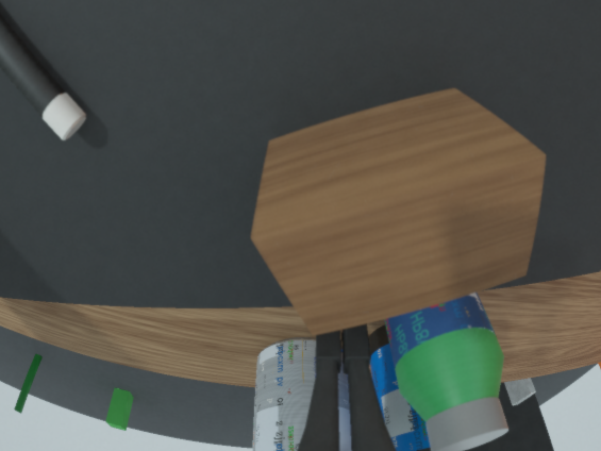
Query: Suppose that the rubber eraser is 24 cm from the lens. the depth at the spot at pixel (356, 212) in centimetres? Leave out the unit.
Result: 7
